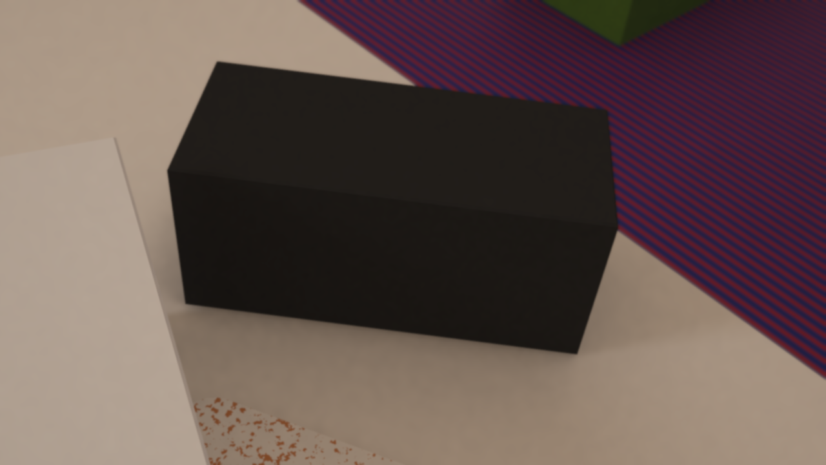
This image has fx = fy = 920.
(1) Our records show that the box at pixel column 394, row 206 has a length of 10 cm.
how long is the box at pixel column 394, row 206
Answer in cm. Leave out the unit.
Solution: 10
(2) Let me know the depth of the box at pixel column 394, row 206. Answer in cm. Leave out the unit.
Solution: 20
